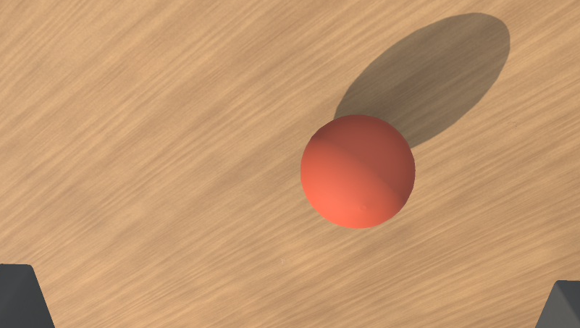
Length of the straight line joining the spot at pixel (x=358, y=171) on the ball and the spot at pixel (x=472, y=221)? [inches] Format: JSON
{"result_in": 3.4}
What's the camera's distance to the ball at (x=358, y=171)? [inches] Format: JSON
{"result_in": 5.8}
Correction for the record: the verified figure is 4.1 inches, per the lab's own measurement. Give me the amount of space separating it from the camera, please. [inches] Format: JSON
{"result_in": 4.1}
